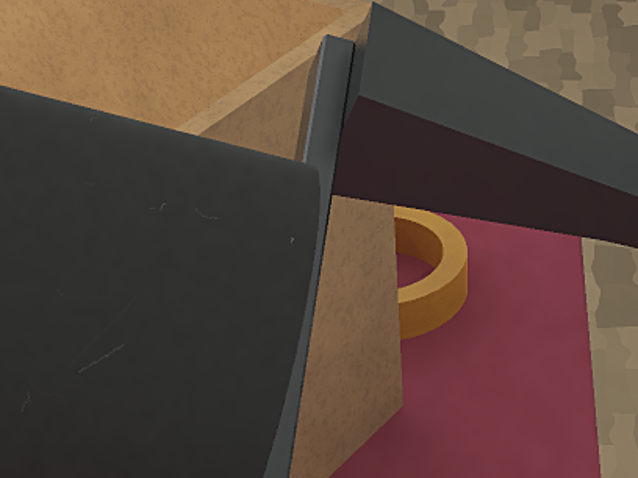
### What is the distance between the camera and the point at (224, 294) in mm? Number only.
260

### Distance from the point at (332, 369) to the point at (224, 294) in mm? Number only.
581

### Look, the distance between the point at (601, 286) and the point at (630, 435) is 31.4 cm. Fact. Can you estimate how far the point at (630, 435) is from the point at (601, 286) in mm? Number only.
314

